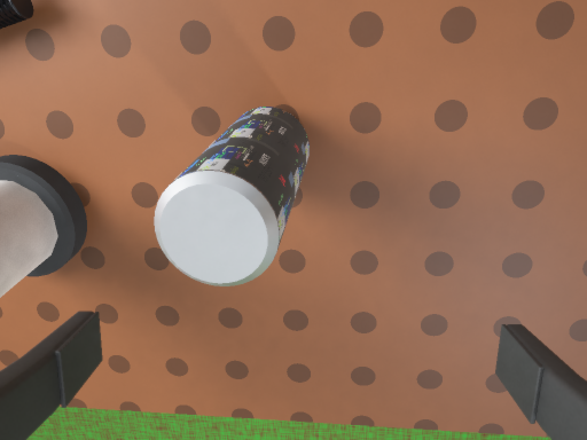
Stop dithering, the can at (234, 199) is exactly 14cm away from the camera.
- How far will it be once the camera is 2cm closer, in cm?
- Going by the figure you gave, it's 12cm.
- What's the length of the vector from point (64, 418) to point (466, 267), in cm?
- I get 103.2cm.
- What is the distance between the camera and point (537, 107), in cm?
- It's 21.2cm away.
